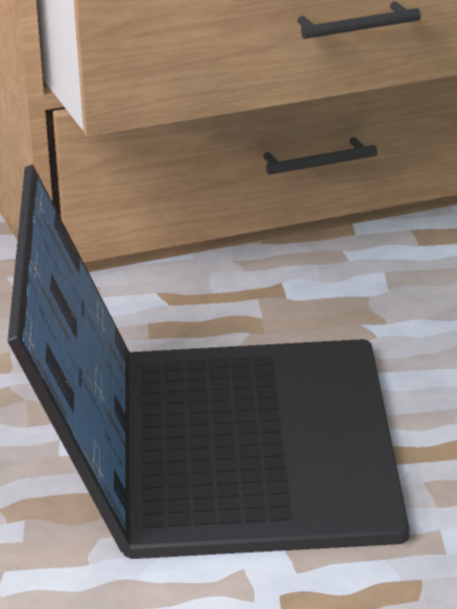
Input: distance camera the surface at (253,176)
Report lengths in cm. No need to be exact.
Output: 221cm
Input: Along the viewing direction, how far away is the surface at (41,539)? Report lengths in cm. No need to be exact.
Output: 179cm
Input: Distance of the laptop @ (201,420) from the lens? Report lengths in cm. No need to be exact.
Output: 192cm
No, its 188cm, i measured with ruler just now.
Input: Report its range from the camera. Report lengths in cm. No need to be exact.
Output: 188cm
